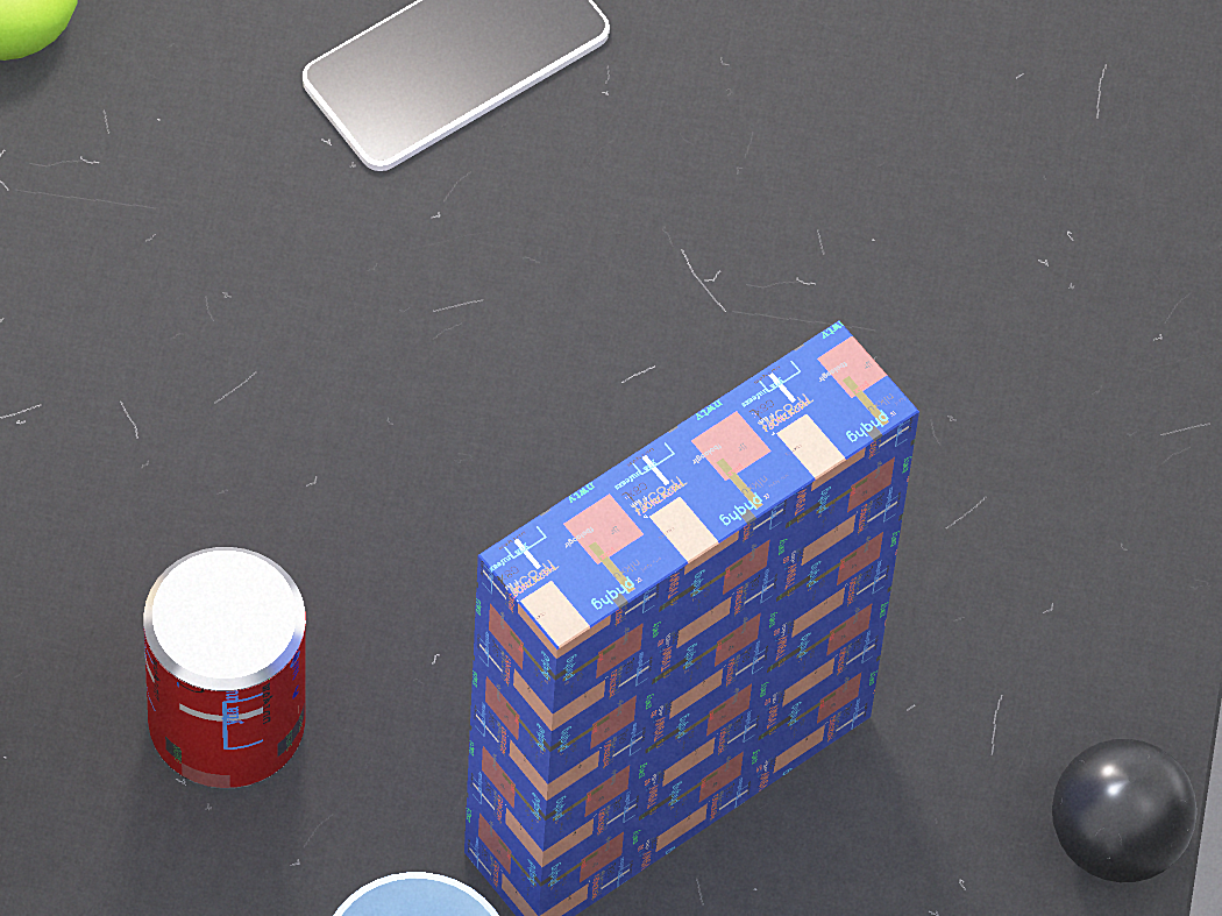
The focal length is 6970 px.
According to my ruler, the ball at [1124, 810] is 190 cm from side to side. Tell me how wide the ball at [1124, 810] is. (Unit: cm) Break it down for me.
190 cm can't be right, so I'll go by the picture.
Distance: about 320.8 cm
Endpoints: (1052, 810), (1196, 810)
Size in the image = 1196 - 1052 = 144 px
True size = distance * size in the image / focal length = 320.8 * 144 / 6970 = 6.6 cm
